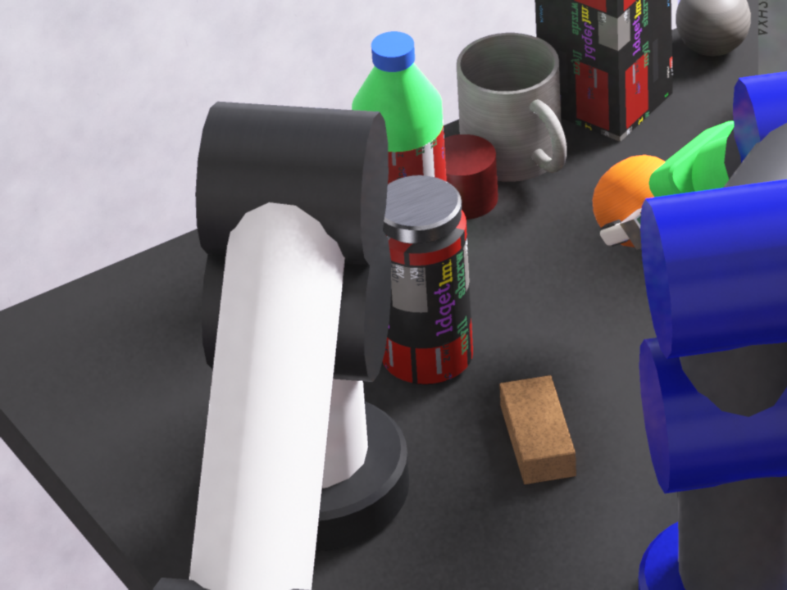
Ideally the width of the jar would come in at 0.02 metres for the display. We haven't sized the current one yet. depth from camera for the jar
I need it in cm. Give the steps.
True size ≈ 5.4 cm
Edges: (391, 279), (468, 280)
Apparent size = √((468 − 391)² + (280 − 279)²) = 77 px
Focal length ≈ 4120 px
Depth = focal length × true size ÷ apparent size = 4120 × 5.4 ÷ 77 = 288.9 cm
